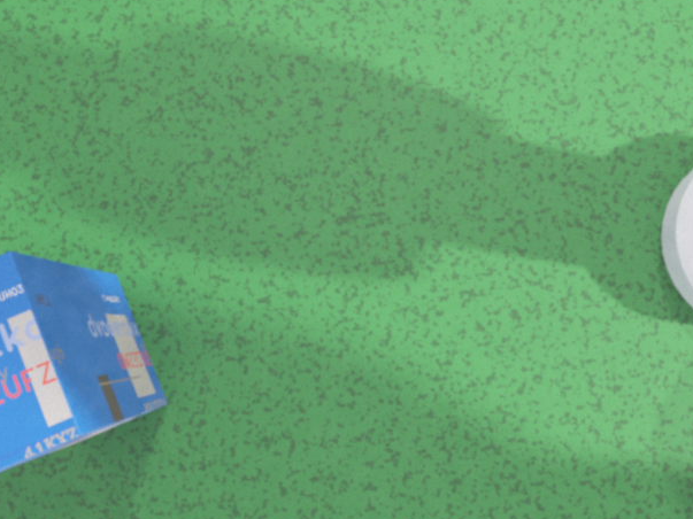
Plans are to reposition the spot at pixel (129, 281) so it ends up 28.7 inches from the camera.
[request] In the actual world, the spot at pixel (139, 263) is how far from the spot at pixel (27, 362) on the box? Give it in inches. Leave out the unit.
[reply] 7.1
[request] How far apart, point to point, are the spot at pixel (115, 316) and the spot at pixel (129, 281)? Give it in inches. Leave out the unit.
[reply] 1.9
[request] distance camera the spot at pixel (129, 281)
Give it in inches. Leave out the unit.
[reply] 22.6
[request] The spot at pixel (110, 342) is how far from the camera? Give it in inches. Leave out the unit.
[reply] 19.7
